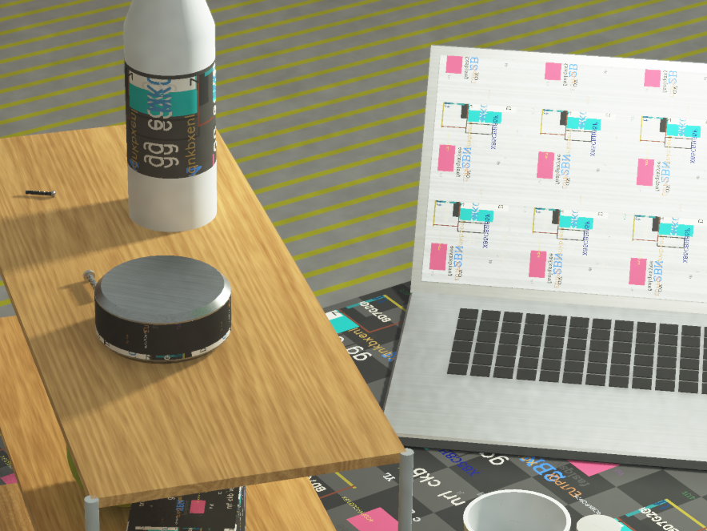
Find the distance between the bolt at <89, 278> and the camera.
It's about 5.8 ft away.

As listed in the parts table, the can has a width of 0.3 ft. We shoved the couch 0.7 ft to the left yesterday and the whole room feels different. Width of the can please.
It's 0.3 ft.

